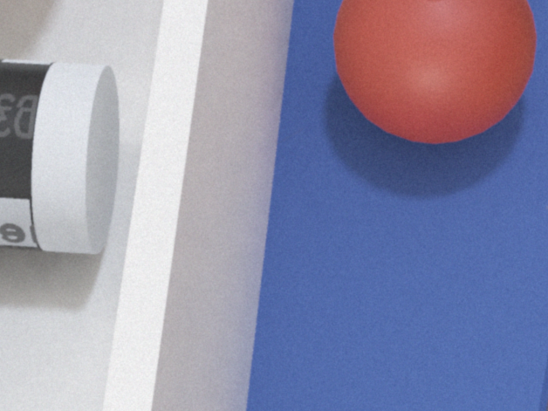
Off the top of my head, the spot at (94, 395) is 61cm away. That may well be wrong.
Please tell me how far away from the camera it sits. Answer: 68.4cm
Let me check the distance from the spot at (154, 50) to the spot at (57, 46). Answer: 3cm
